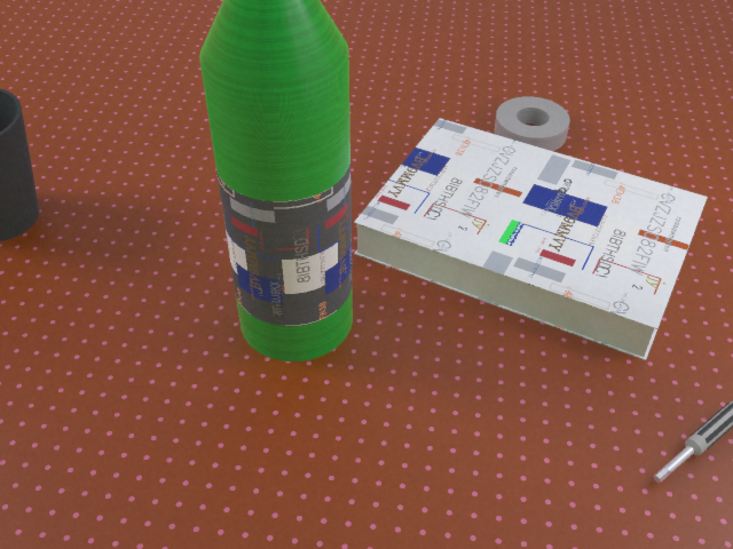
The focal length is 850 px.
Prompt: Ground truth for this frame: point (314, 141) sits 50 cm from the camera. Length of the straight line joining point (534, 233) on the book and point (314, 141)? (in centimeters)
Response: 25 cm.

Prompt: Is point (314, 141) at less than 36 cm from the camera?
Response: Nope.

